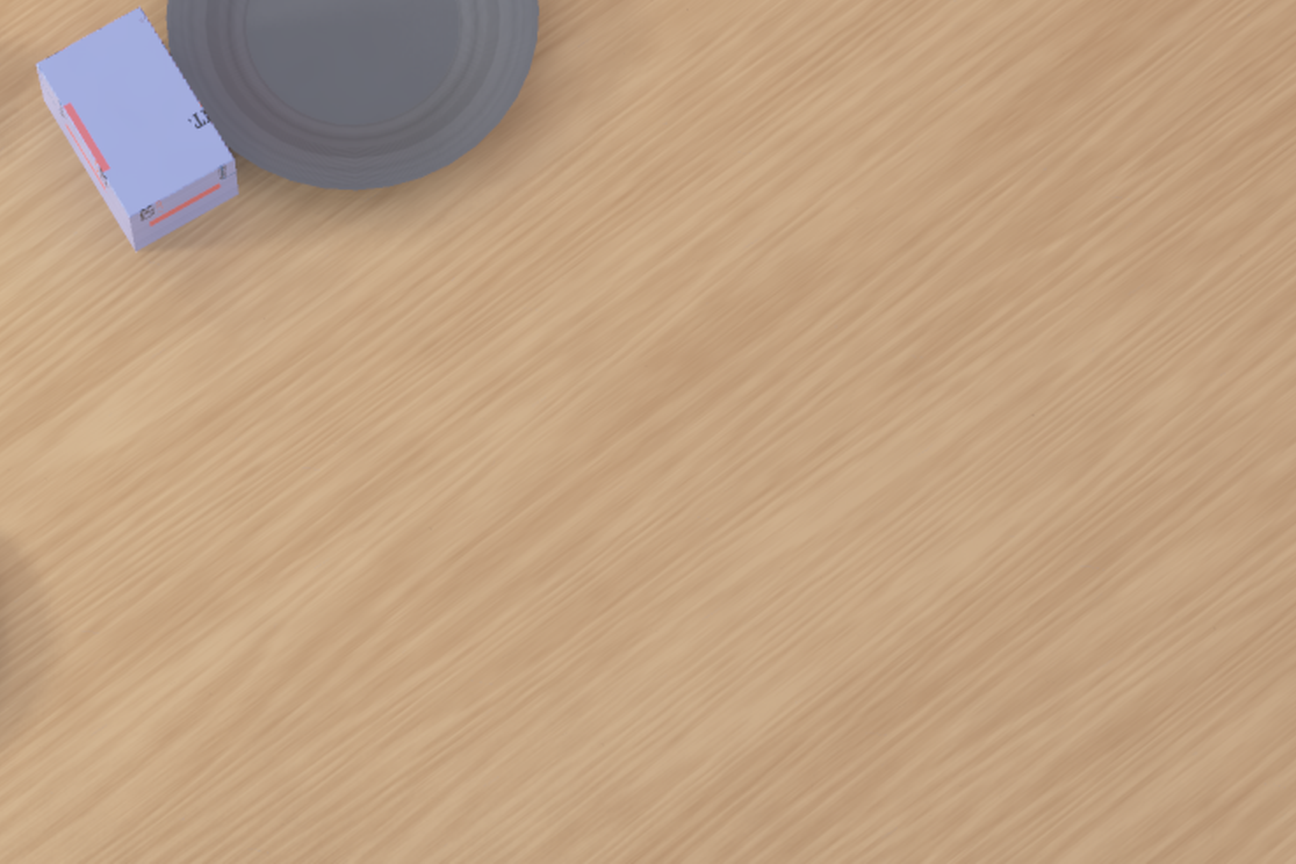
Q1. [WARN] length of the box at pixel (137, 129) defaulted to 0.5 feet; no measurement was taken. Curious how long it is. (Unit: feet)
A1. 0.4

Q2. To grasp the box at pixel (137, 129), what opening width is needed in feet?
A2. 0.3

